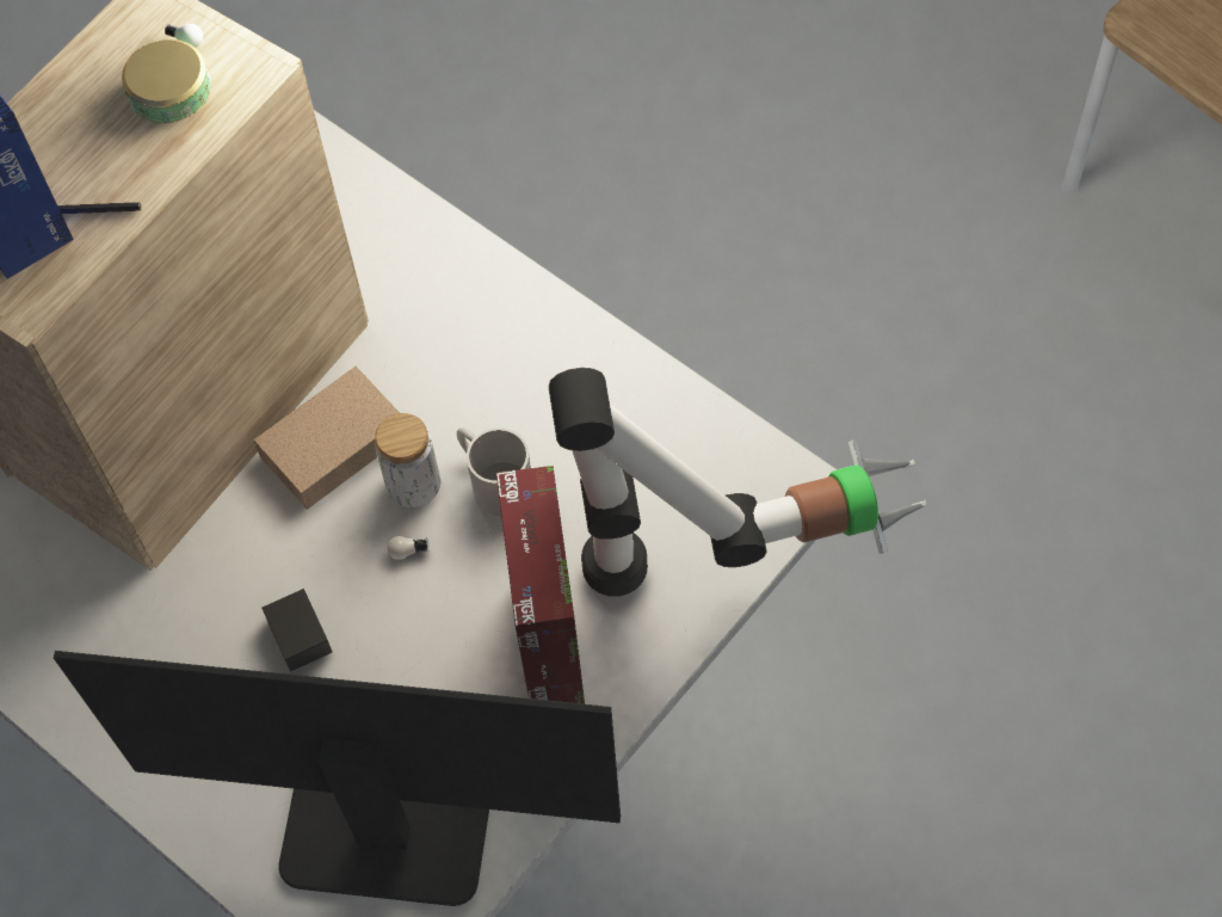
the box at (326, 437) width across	0.11 m
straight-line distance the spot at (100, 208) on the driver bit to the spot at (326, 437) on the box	0.5 m
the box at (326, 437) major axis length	0.16 m
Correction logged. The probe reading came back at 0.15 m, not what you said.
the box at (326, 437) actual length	0.15 m
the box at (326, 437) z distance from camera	2.32 m
